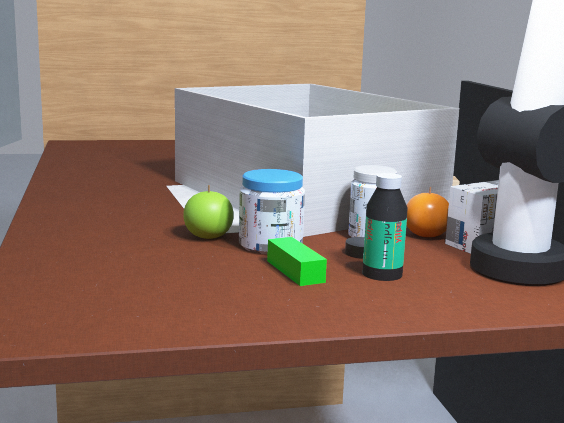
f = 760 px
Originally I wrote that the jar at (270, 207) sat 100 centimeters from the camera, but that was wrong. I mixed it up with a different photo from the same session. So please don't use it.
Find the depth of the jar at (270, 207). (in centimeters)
It's roughly 98.4 centimeters from the lens.
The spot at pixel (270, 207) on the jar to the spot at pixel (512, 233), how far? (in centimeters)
roughly 30.2 centimeters
